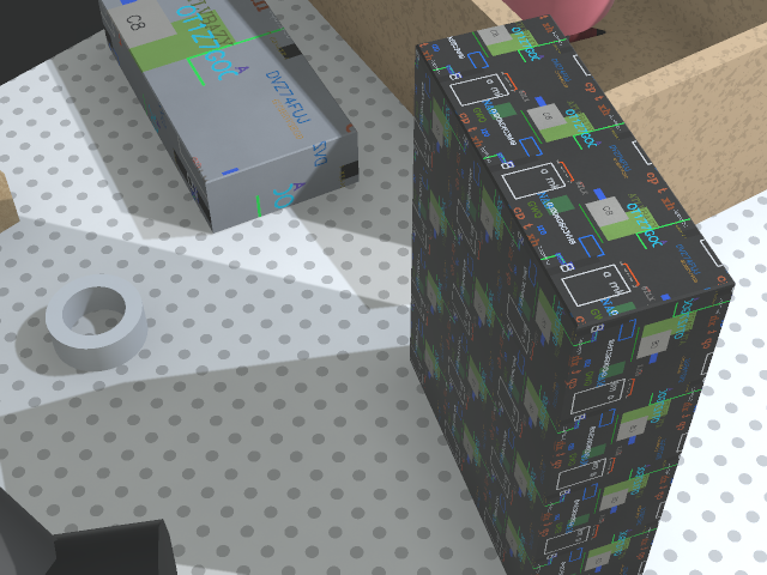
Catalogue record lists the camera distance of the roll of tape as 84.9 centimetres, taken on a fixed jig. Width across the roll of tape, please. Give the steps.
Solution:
Depth ≈ 84.9 cm (your figure)
Edge pixels: (52, 337), (143, 307)
Apparent size = sqrt((143 - 52)^2 + (337 - 307)^2) = 96 px
Focal length ≈ 1270 px
Actual size = depth * apparent size / focal length = 84.9 * 96 / 1270 = 6.4 cm
